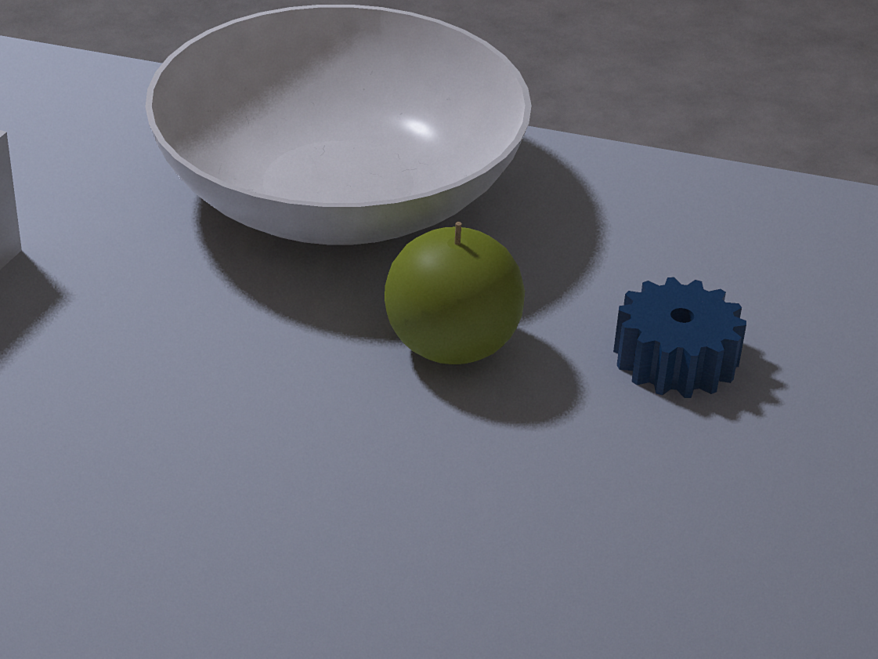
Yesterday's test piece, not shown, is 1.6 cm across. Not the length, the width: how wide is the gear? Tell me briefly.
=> roughly 5.3 cm
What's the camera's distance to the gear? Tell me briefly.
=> 77.2 cm or so.
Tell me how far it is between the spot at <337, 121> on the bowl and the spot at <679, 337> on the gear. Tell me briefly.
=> They're about 24.4 cm apart.
